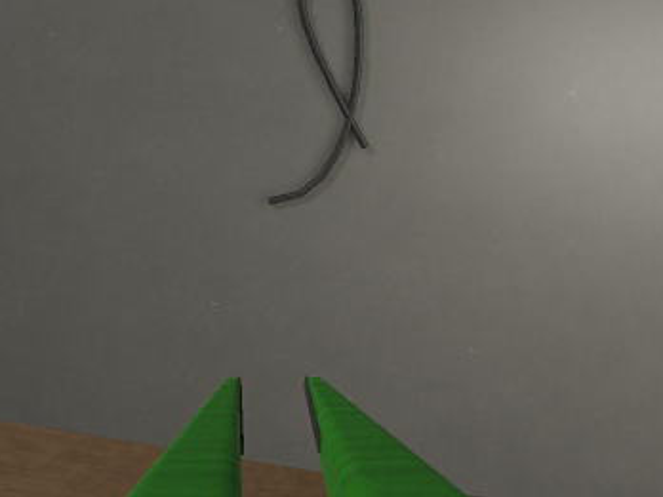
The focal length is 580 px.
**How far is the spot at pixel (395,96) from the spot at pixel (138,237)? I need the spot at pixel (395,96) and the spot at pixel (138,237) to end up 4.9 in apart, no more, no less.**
8.8 in

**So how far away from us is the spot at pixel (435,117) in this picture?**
17.6 in

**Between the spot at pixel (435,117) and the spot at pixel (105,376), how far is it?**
13.5 in

